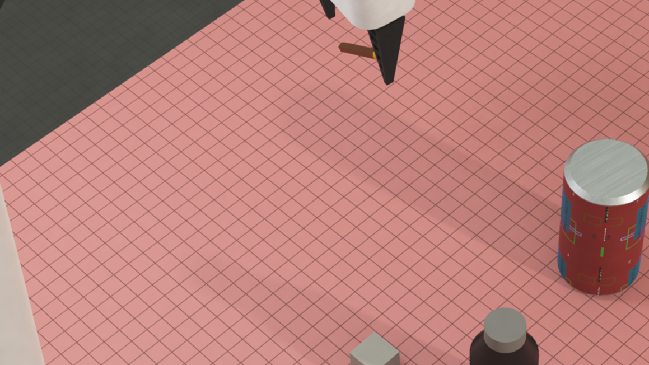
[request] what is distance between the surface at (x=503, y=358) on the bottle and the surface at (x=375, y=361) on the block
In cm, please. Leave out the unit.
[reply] 12.5
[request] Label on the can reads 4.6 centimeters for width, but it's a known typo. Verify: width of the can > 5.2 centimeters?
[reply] yes
